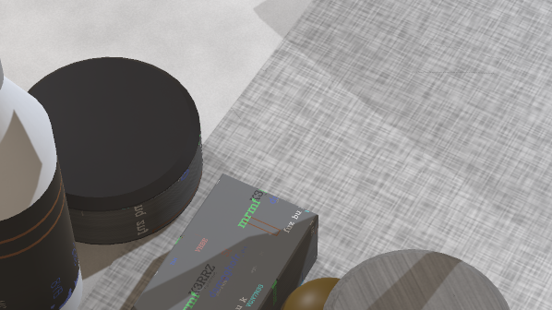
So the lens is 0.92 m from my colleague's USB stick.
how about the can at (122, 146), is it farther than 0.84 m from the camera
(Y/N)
N
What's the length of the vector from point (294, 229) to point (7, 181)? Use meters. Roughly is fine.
0.13
